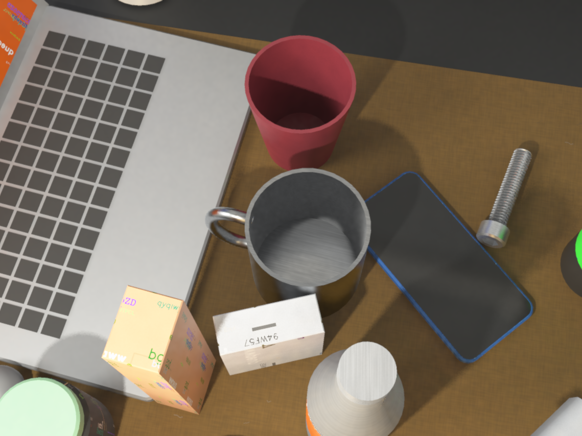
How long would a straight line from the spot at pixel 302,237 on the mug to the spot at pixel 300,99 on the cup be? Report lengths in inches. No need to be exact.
around 5 inches
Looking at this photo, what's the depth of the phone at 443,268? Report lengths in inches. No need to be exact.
around 26 inches
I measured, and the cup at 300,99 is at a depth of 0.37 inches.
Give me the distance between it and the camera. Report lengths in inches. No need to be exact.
About 28 inches, going by the photo. Is 0.37 inches a typo?
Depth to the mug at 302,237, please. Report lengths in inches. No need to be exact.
around 27 inches
